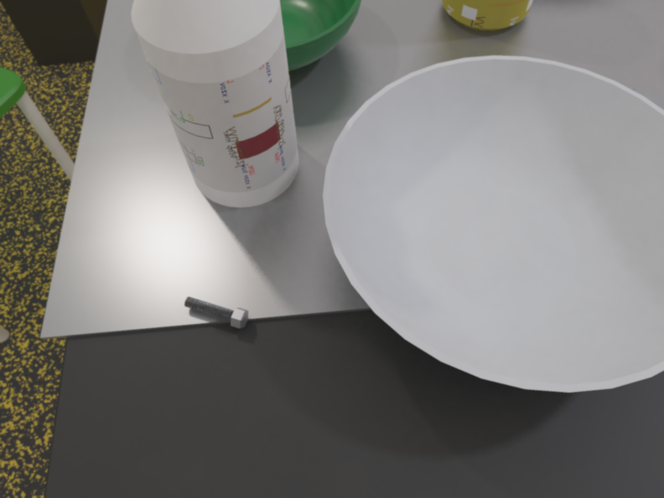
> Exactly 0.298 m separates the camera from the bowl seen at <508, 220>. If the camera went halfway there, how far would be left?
That would be 0.149 m.
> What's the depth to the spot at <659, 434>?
The depth is 0.245 m.
